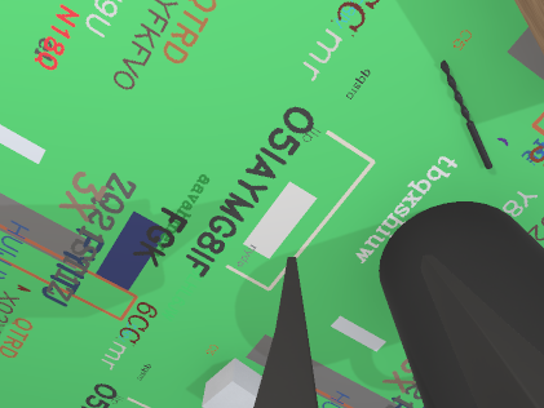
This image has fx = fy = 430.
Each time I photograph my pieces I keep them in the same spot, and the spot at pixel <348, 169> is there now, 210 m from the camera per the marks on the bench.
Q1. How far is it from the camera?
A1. That 210 m doesn't fit this picture. I'd estimate 212 millimetres.

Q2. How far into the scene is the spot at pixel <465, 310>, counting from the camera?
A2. 105 millimetres

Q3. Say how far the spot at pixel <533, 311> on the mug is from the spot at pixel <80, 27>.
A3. 209 millimetres

